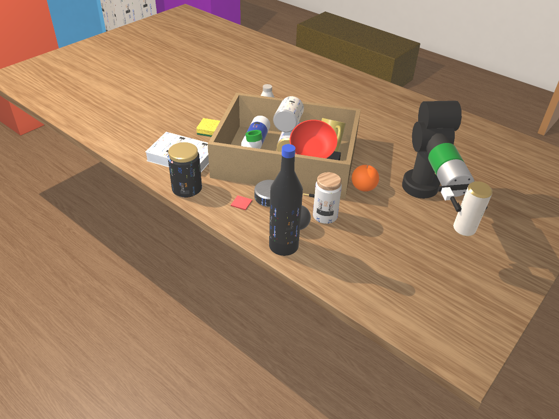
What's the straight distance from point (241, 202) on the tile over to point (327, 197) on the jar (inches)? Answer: 10.1 inches
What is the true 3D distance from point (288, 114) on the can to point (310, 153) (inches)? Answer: 5.3 inches
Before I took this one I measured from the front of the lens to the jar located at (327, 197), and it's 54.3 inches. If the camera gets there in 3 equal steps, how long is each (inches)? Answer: 18.1 inches
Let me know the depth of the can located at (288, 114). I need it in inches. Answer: 62.3 inches
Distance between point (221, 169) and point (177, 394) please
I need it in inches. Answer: 31.1 inches
